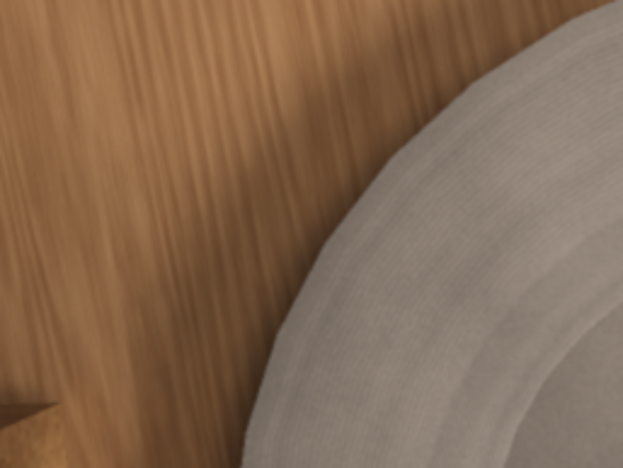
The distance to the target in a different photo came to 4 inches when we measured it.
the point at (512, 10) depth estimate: 6 inches
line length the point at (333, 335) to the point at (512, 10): 3 inches
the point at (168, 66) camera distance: 7 inches
